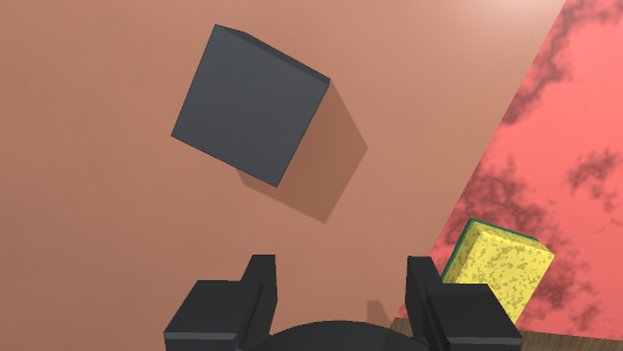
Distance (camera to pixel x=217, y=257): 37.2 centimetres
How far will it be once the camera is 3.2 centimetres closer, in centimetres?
34
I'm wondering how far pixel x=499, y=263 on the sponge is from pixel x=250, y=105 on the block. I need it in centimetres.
25.8
